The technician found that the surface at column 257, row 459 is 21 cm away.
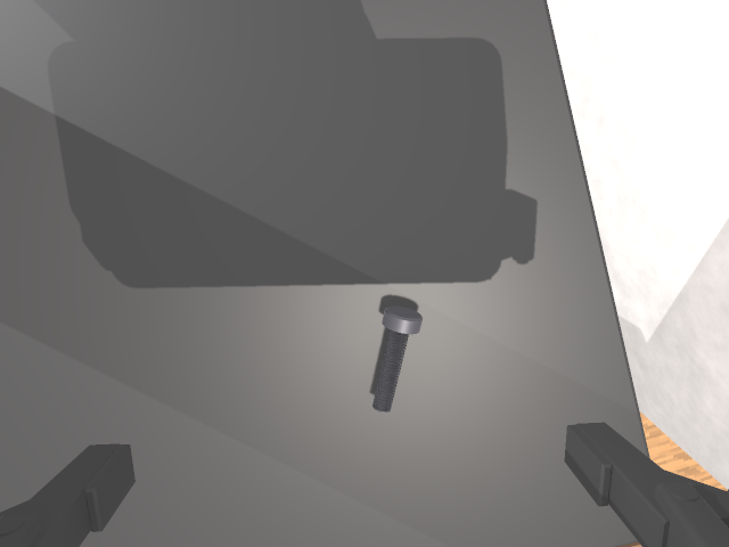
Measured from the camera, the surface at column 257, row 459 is 21 cm away.
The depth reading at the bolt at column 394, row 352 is 19 cm.
